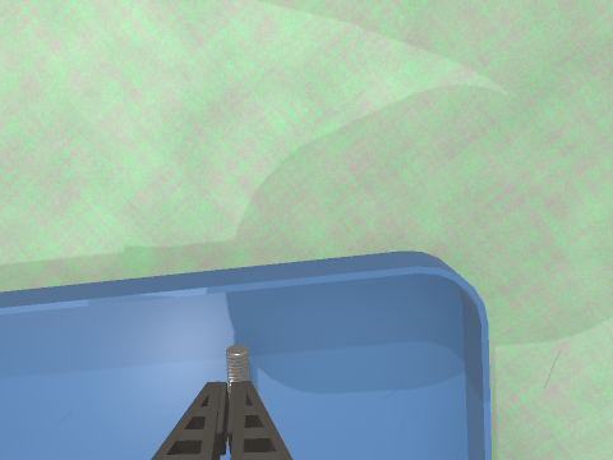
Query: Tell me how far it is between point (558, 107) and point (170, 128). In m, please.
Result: about 0.127 metres
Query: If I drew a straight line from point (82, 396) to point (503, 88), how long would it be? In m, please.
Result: about 0.184 metres
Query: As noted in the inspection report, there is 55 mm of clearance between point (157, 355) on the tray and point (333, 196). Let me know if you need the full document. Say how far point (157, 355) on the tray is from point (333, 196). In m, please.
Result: 0.055 metres
